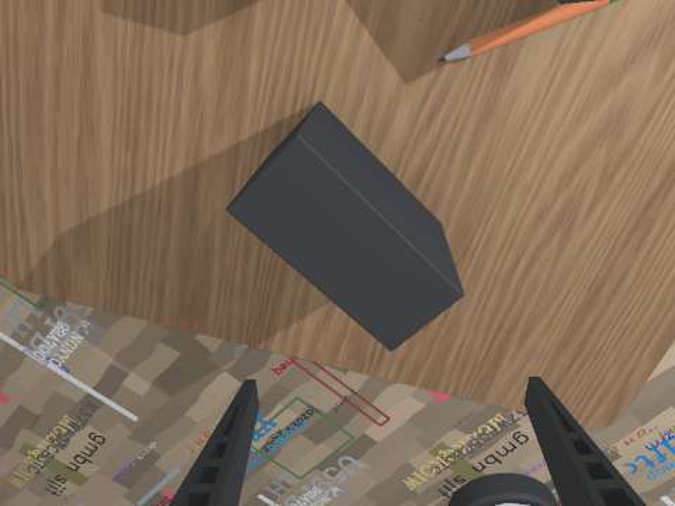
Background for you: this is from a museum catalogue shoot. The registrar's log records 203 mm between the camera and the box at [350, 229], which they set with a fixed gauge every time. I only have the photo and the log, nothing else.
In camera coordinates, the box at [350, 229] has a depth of 203 mm.
